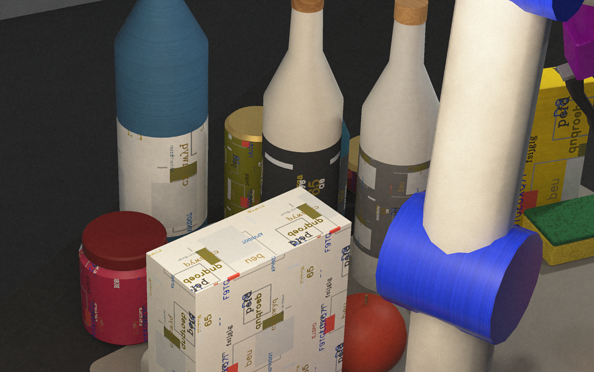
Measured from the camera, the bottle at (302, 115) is 1440 millimetres away.
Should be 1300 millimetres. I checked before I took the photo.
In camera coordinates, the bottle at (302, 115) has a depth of 1300 millimetres.
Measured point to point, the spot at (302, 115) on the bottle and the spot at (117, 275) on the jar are 203 millimetres apart.
